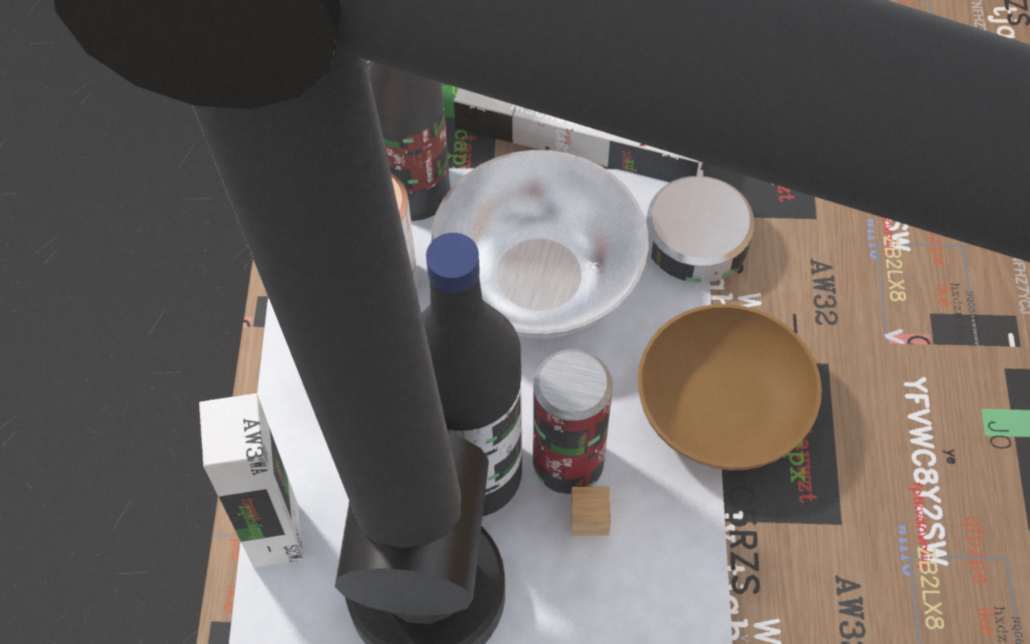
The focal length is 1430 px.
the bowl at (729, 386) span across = 14 centimeters
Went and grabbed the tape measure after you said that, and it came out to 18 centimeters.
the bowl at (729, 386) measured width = 18 centimeters
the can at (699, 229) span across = 11 centimeters
